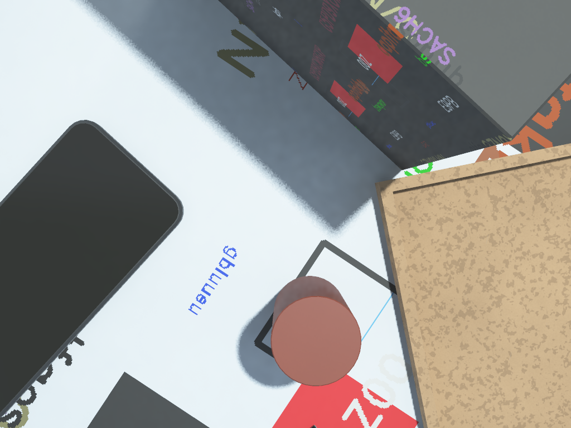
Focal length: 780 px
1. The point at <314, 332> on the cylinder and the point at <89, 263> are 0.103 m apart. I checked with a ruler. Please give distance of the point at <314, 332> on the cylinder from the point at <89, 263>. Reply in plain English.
Using the given value, 0.103 m.
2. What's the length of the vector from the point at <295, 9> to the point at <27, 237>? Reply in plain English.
It comes to 0.149 m.
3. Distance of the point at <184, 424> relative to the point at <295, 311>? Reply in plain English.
It comes to 0.094 m.
